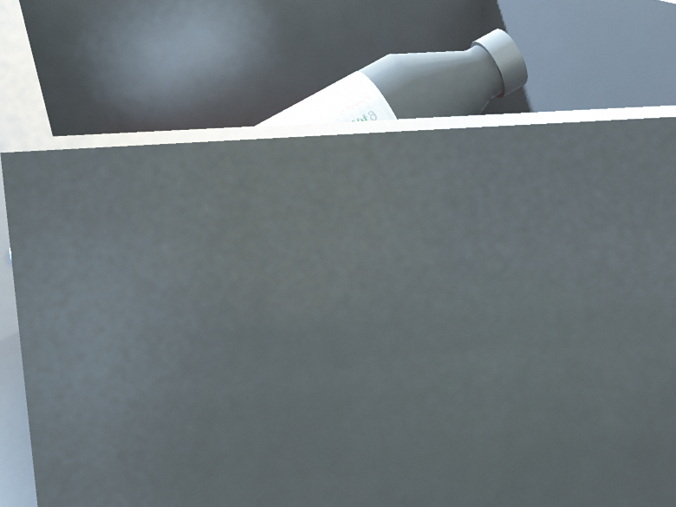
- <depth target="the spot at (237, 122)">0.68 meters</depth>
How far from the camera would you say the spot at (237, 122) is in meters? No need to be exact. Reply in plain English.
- Depth: 0.68 meters.
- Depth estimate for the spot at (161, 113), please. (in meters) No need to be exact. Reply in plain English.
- 0.66 meters from the camera.
